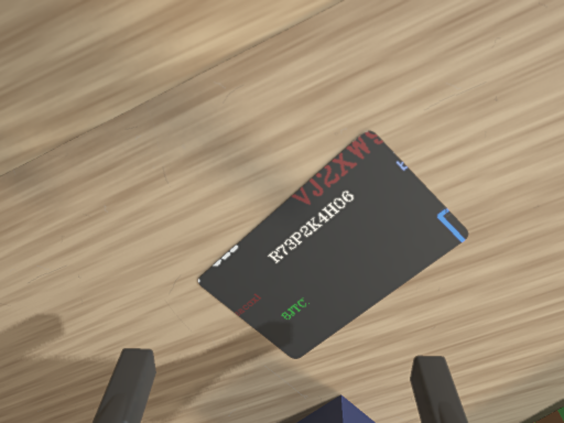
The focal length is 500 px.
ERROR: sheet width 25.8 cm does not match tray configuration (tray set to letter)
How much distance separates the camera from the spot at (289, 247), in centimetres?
17.9 cm.
